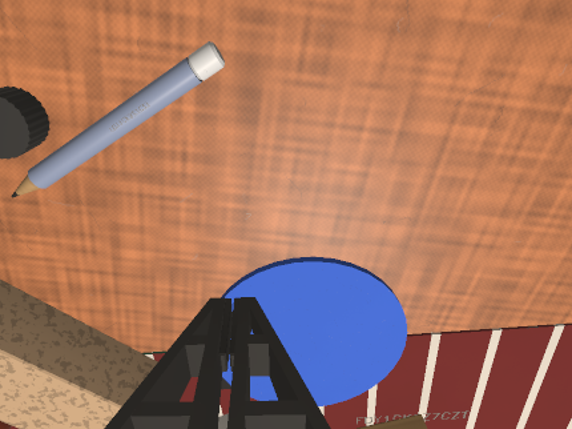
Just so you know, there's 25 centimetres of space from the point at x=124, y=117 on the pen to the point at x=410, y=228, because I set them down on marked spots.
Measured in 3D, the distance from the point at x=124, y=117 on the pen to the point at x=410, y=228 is 25 centimetres.
